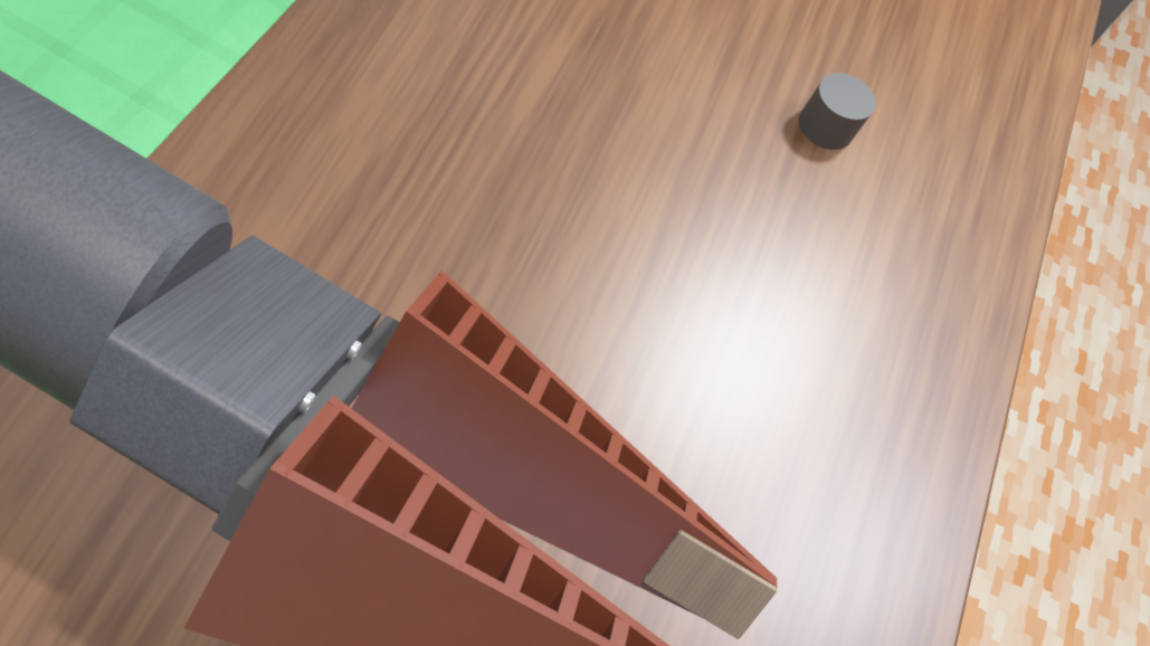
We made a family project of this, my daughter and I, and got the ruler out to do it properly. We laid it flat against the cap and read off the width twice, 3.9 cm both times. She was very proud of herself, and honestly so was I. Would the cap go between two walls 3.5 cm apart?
no

